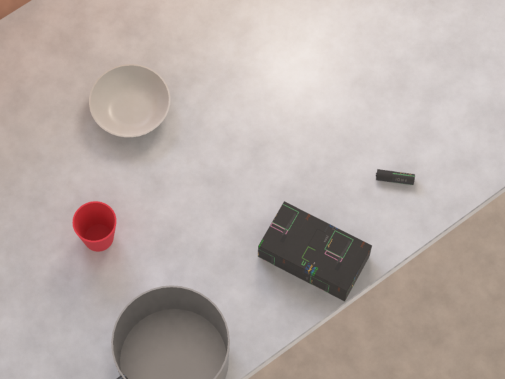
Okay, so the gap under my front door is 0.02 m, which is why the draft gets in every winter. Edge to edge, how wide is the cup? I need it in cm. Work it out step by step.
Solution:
Depth ≈ 257.0 cm
Edges: (72, 226), (115, 226)
Apparent span = 115 − 72 = 43 px
Focal length ≈ 1440 px
True span = depth × apparent span / focal length = 257.0 × 43 / 1440 = 7.7 cm
